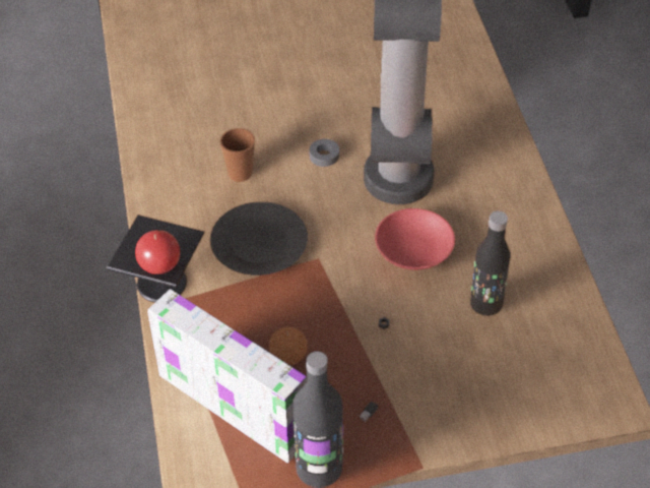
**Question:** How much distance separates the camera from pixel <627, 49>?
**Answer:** 4.17 m

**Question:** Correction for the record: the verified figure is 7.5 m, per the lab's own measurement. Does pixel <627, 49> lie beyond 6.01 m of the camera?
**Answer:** yes

